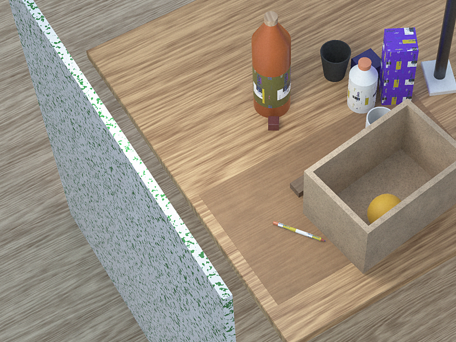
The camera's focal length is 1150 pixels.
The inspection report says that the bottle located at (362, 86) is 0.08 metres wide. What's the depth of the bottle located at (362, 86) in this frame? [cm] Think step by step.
Physical size = 8.0 cm (as stated)
Edges: (348, 83), (376, 86)
Size in pixels = √((376 − 348)² + (86 − 83)²) = 28 px
Distance = focal length × physical size / size in pixels = 1150 × 8.0 / 28 = 328.6 cm
